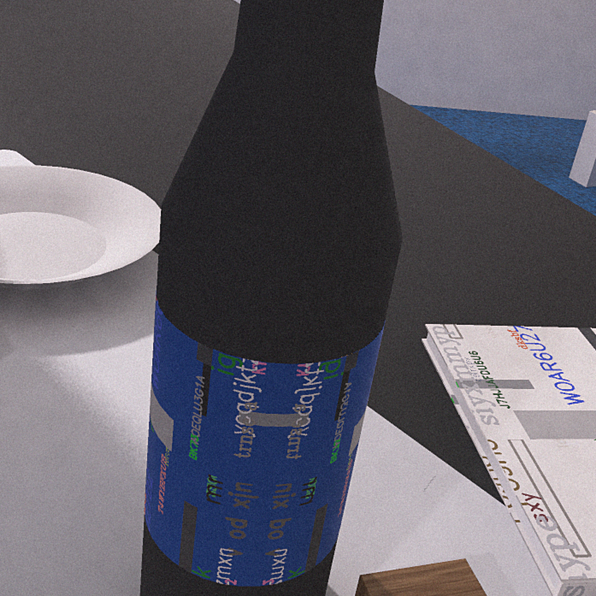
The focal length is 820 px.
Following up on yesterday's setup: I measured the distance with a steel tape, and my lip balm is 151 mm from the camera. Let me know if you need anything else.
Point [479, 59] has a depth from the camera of 3277 mm.
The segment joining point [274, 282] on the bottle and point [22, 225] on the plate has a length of 328 mm.
